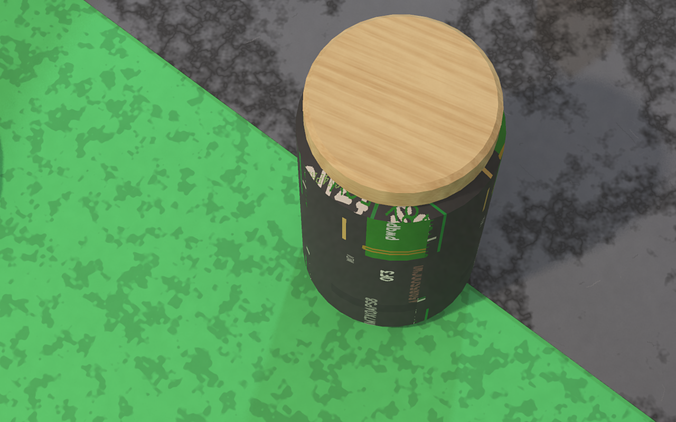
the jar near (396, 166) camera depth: 44.9 cm
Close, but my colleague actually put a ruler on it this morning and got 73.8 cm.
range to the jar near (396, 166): 73.8 cm
